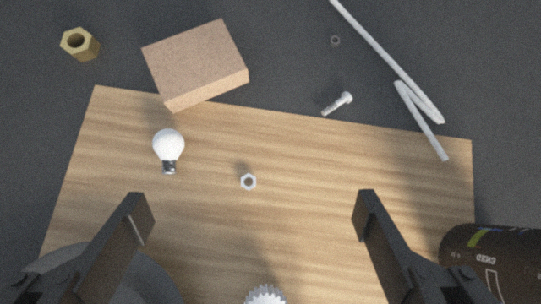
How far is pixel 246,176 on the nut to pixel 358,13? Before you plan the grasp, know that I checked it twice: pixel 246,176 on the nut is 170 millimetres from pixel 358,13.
170 millimetres
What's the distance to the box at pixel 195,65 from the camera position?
~171 millimetres
